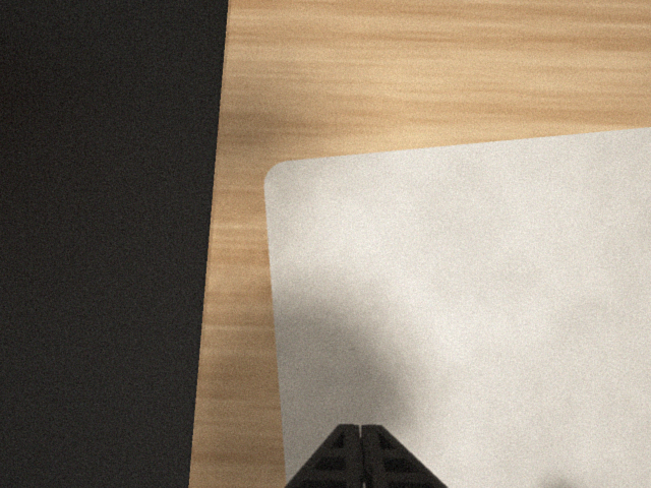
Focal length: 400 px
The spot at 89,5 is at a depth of 1078 mm.
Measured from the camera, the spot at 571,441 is 149 mm away.
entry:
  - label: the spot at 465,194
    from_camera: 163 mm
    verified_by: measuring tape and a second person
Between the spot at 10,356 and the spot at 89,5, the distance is 932 mm.
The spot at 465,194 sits 163 mm from the camera.
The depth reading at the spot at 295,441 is 150 mm.
